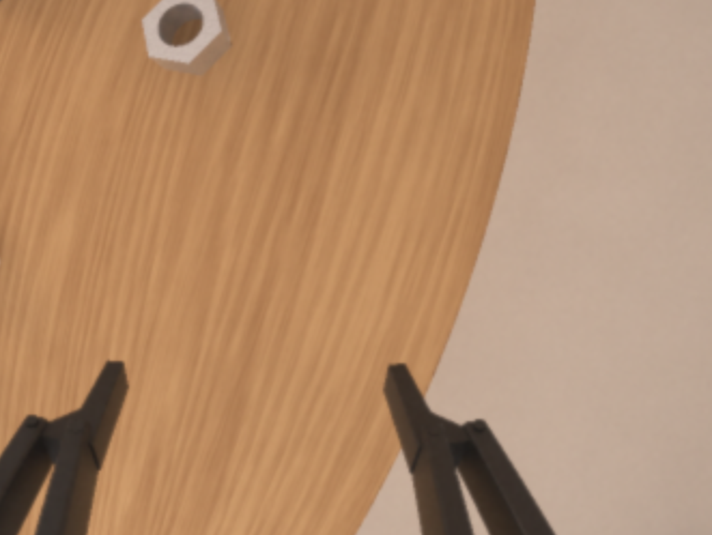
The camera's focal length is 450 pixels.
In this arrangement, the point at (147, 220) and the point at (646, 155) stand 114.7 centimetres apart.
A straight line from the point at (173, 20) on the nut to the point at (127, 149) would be 6.8 centimetres long.
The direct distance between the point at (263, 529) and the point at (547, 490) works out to 108.3 centimetres.
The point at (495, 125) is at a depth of 19.7 centimetres.
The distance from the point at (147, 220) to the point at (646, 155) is 114.7 centimetres.
